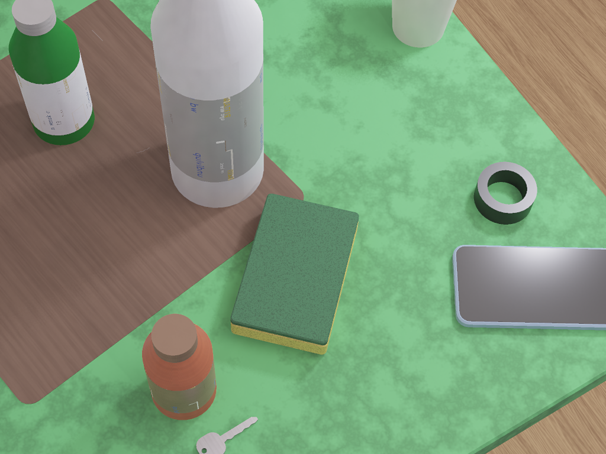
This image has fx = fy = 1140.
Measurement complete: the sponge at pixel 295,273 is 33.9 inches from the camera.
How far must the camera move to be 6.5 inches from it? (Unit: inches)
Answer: 27.4 inches.
